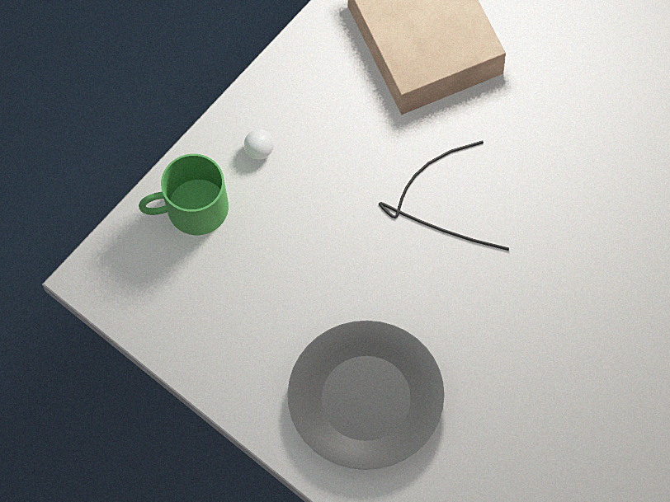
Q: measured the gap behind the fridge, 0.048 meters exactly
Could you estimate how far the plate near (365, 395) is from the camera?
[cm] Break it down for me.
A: Actual span ~ 21.0 cm
Opposite edges: (312, 341), (419, 448)
Span in pixels = sqrt((419 - 312)**2 + (448 - 341)**2) = 151 px
Focal length ~ 2070 px
Depth = focal length * actual span / span in pixels = 2070 * 21.0 / 151 = 287.9 cm
